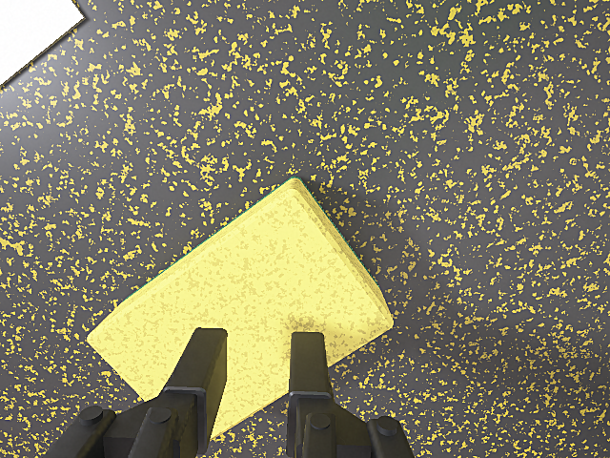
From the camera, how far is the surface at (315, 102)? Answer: 16.9 cm
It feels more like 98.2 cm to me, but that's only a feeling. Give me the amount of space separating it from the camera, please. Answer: 16.9 cm
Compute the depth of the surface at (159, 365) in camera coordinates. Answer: 16.1 cm
